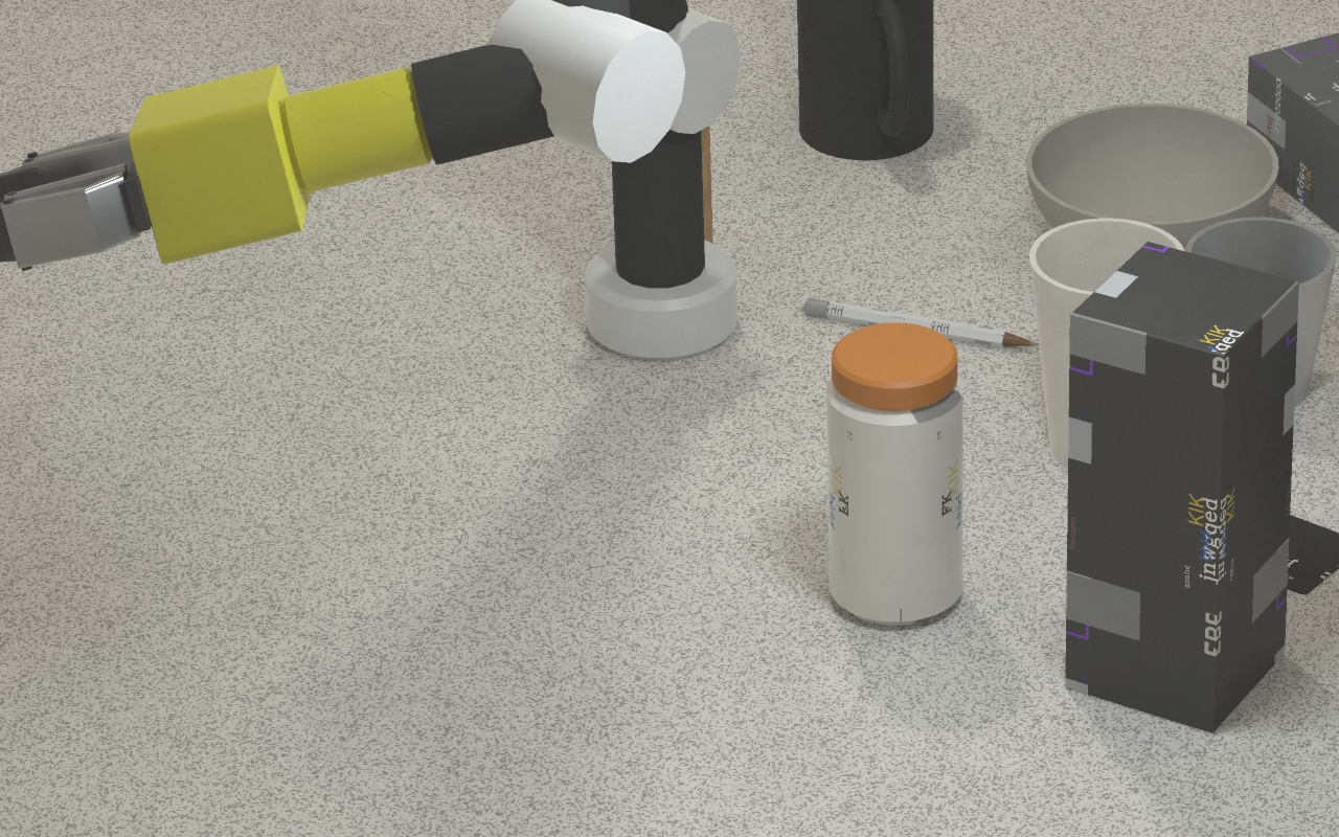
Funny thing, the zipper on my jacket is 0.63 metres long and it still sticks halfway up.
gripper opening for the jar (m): 0.06
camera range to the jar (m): 2.39
